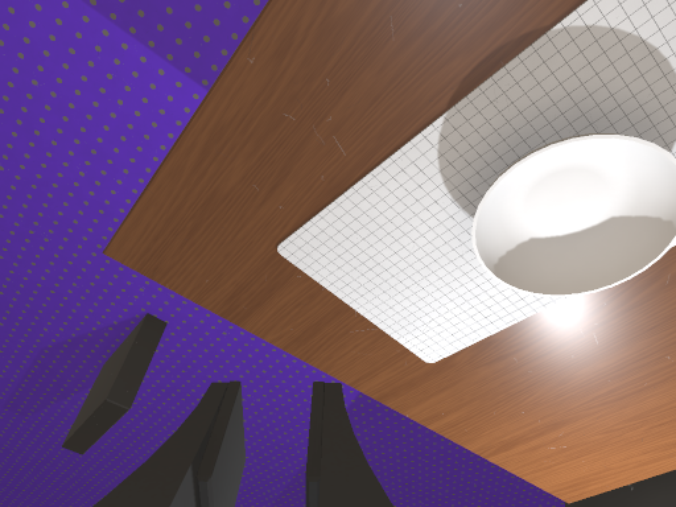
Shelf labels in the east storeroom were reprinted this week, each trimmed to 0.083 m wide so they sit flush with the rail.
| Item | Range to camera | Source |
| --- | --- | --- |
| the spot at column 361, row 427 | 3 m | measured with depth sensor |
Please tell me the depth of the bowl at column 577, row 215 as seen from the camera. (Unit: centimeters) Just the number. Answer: 61.2
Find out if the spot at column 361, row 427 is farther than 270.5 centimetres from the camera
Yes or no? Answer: Yes
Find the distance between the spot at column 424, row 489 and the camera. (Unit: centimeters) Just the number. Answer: 346.3
